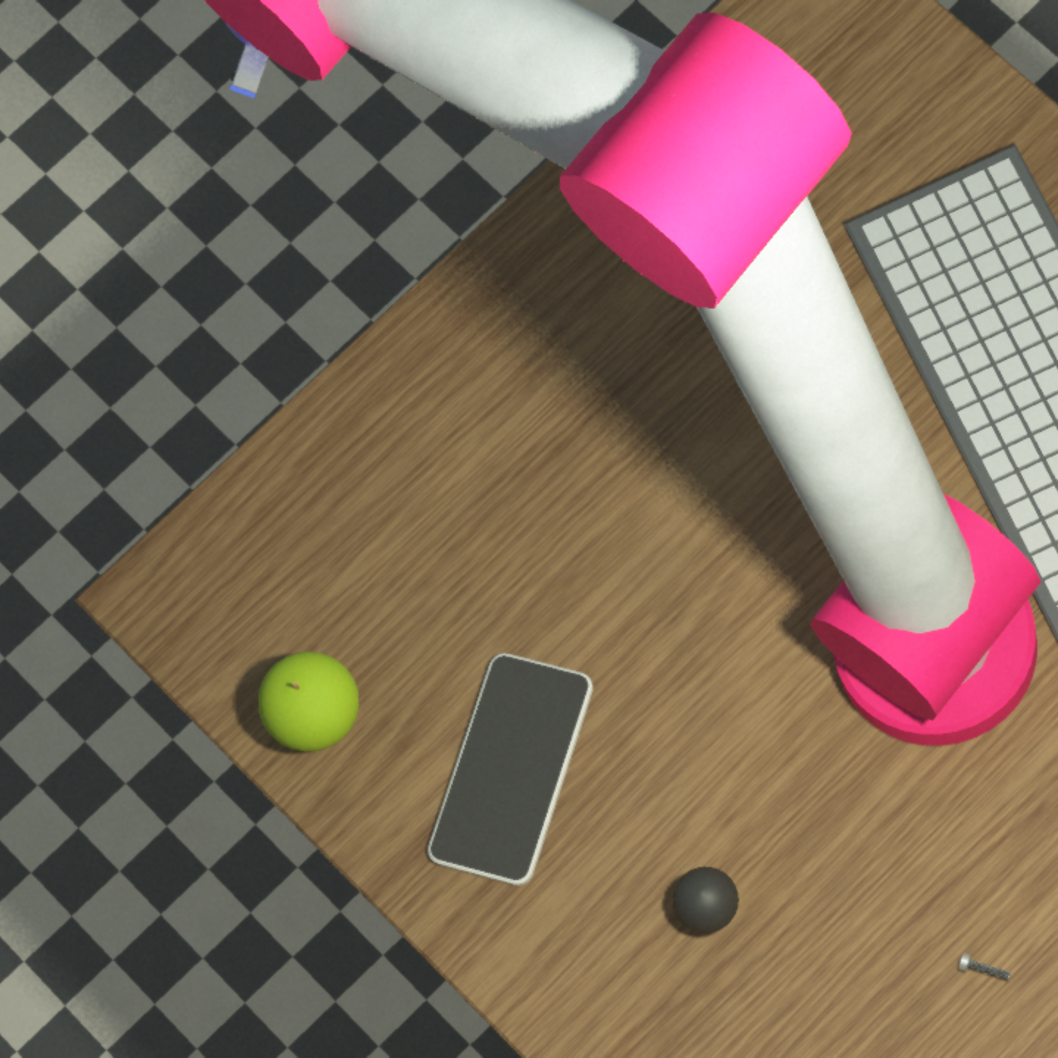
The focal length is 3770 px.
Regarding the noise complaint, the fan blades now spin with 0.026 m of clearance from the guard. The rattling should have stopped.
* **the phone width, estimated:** 0.07 m
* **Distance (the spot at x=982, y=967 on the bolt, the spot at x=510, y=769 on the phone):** 0.34 m
